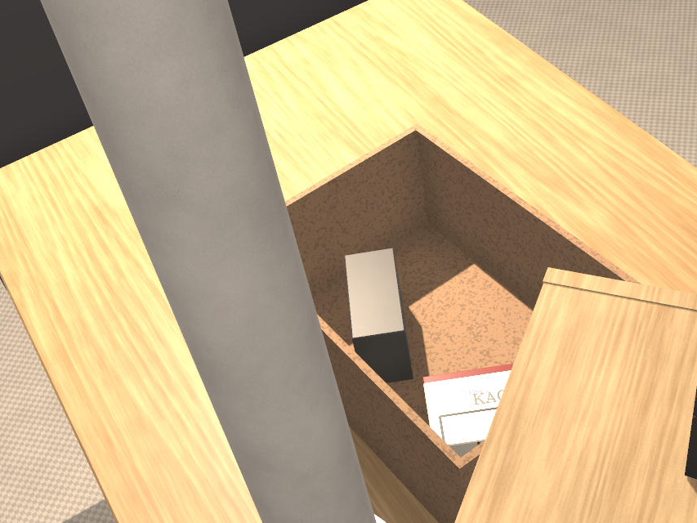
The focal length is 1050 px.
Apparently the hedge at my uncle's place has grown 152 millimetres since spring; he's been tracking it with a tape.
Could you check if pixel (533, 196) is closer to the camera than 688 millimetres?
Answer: No
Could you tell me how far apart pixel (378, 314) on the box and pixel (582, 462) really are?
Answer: Roughly 457 millimetres
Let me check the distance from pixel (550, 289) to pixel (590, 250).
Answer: Roughly 343 millimetres
